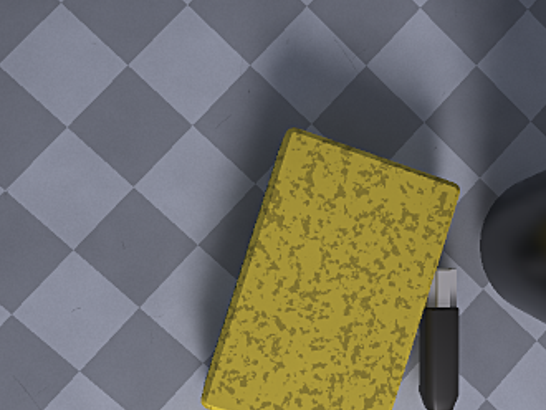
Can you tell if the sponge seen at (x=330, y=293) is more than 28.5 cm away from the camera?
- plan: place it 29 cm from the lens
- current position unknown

no

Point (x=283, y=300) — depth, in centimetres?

21 cm

